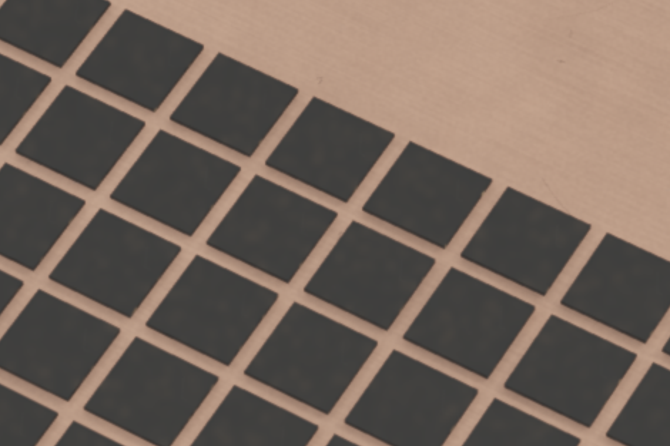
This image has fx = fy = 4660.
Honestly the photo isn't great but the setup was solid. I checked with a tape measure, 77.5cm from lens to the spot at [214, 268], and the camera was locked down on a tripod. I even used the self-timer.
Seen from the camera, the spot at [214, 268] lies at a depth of 77.5cm.
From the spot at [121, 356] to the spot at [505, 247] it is 6.7cm.
